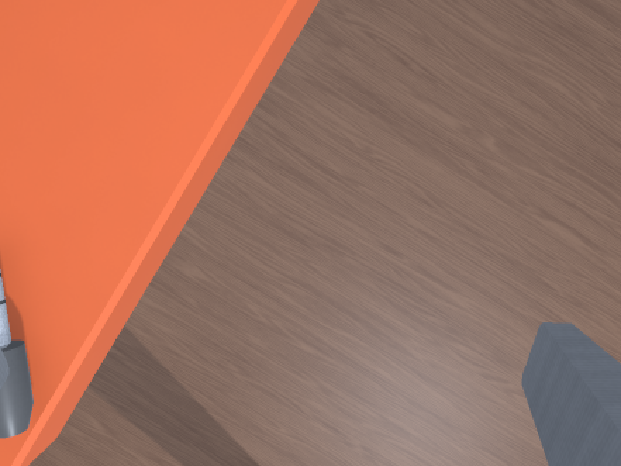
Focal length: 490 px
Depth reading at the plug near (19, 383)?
13.9 cm
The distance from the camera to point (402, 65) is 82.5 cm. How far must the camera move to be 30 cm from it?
52.5 cm
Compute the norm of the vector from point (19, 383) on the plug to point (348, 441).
84.6 cm
